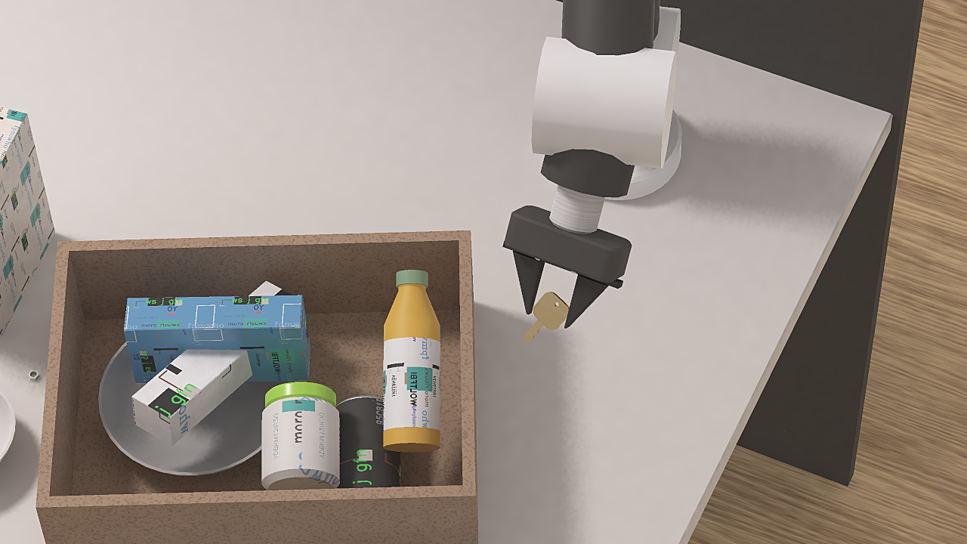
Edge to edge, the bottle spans 0.05 meters.
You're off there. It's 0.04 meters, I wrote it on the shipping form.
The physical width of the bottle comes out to 0.04 meters.
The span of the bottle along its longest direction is 0.13 meters.
